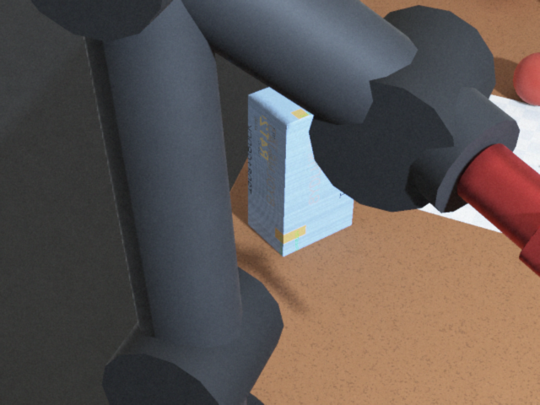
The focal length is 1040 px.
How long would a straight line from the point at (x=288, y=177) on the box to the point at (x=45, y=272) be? Approximately 1.234 m
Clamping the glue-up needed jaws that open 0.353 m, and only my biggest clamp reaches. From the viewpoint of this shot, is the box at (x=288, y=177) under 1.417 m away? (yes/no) Yes
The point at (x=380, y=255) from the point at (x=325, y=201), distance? Approximately 0.083 m
